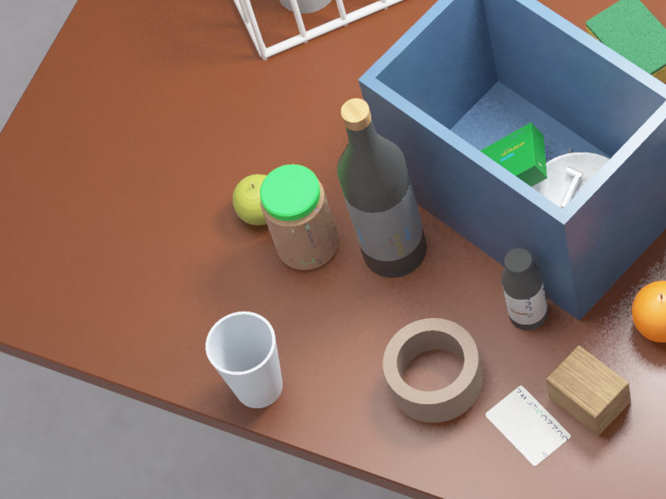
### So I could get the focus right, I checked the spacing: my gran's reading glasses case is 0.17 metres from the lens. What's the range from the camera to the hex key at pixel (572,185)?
2.75 metres

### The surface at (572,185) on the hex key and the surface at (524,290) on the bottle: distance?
0.19 metres

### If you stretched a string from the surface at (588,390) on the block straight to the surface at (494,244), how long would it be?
0.22 metres

